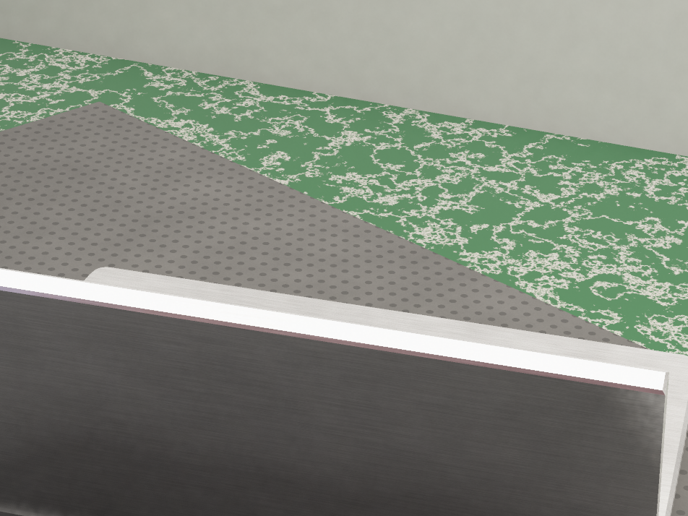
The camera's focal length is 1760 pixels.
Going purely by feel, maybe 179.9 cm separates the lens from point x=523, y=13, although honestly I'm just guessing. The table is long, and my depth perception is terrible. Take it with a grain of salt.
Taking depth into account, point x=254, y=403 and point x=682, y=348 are 197.4 cm apart.
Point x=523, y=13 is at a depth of 312.4 cm.
